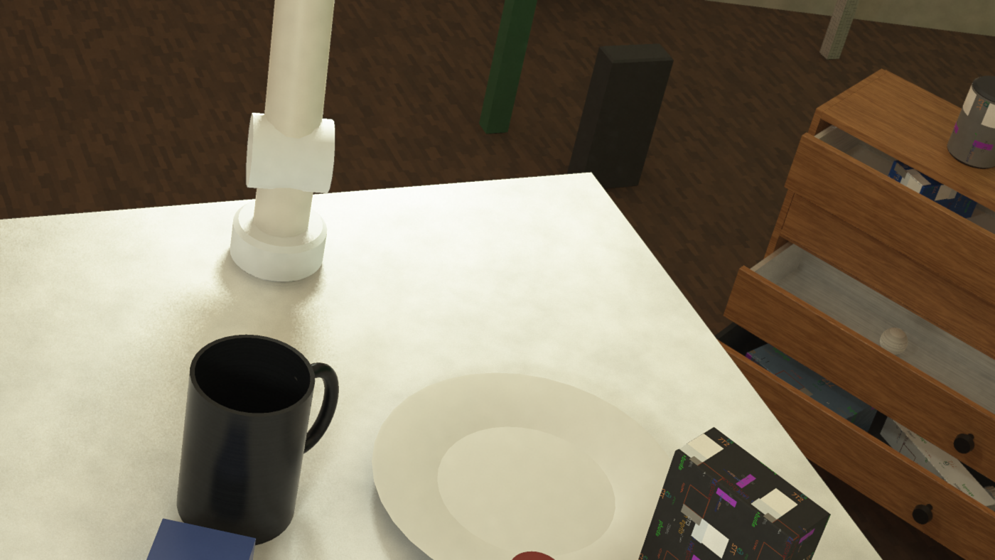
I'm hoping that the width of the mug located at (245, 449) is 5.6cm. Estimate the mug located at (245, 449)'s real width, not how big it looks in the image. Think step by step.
Distance ~ 104.4 cm
Edges: (185, 417), (303, 453)
Apparent span = sqrt((303 - 185)**2 + (453 - 417)**2) = 123 px
Focal length ~ 1660 px
True span = distance * apparent span / focal length = 104.4 * 123 / 1660 = 7.7 cm
